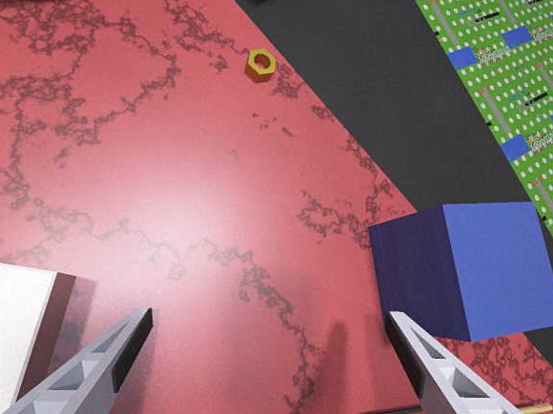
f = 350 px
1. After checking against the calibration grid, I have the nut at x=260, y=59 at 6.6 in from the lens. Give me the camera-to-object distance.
6.6 in.
